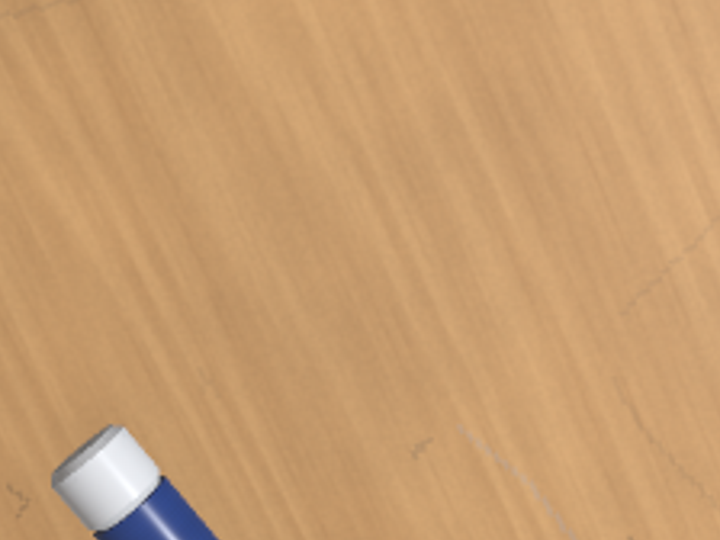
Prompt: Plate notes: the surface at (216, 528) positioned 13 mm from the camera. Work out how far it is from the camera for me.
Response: Roughly 13.2 centimeters. The 13 mm figure must have the wrong number or unit.

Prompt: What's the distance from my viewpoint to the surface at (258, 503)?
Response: 13.2 centimeters

